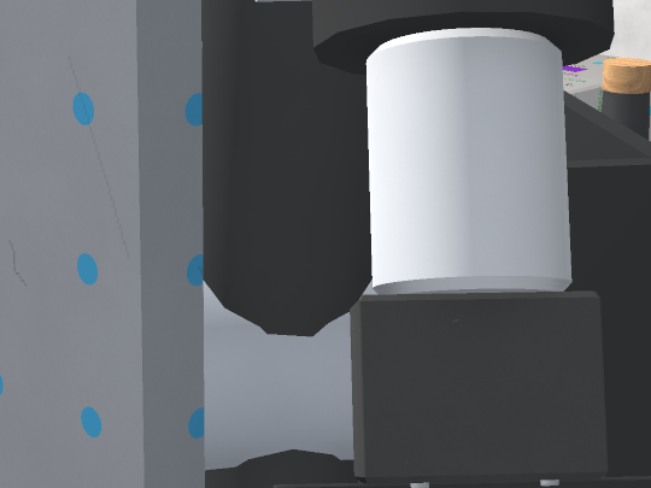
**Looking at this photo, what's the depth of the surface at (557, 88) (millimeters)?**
The camera is separated from the surface at (557, 88) by 471 mm.

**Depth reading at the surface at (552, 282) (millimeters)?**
The surface at (552, 282) sits 461 mm from the camera.

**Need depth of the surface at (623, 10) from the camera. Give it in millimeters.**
The depth of the surface at (623, 10) is 3612 mm.

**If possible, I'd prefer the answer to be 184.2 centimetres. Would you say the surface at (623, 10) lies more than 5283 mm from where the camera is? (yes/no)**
No.

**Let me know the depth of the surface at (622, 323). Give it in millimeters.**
The z-distance from the camera to the surface at (622, 323) is 904 mm.

